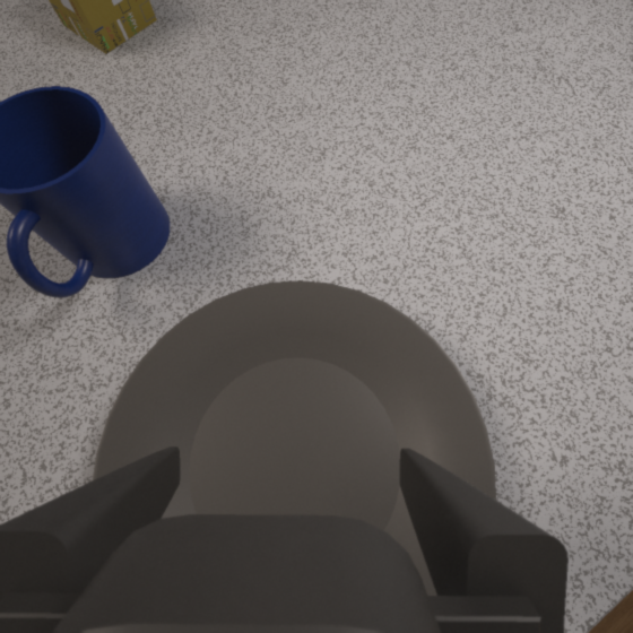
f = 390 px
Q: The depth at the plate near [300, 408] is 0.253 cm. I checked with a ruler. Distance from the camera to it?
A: 0.253 cm can't be right. It looks like about 0.253 metres.
